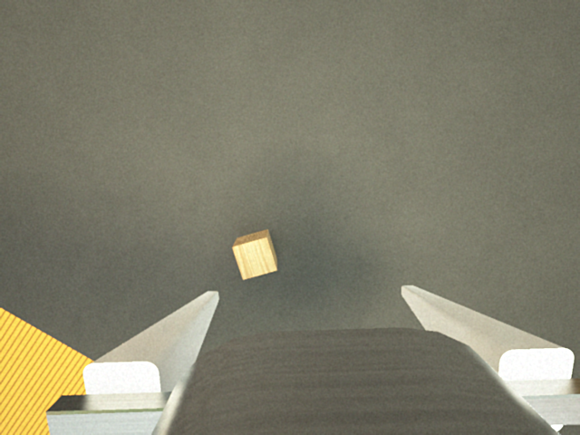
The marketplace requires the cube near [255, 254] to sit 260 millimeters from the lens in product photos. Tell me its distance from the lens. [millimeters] 234
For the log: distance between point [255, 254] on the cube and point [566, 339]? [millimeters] 321
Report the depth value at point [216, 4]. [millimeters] 225
